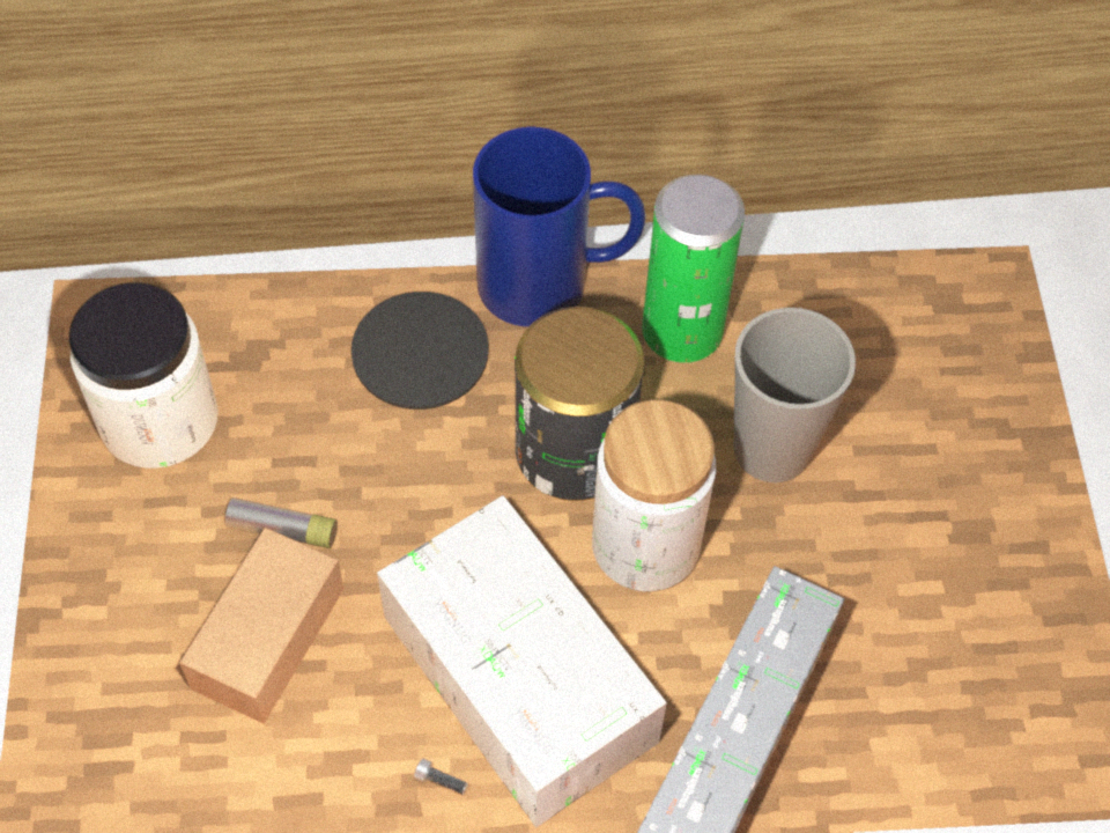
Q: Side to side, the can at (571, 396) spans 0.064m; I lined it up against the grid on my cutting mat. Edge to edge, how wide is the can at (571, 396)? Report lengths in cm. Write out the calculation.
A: True size ≈ 6.4 cm, as given
Answer: 6.4 cm
